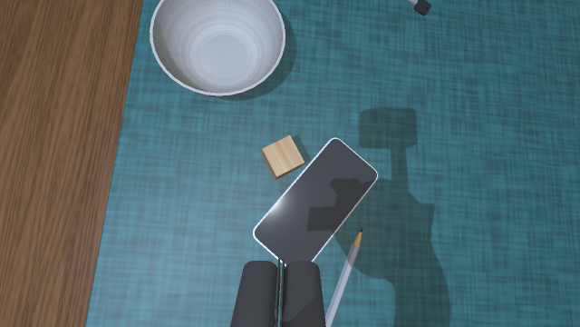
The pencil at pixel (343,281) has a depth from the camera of 321 millimeters.
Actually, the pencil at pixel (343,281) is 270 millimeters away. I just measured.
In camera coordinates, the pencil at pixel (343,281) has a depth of 270 millimeters.
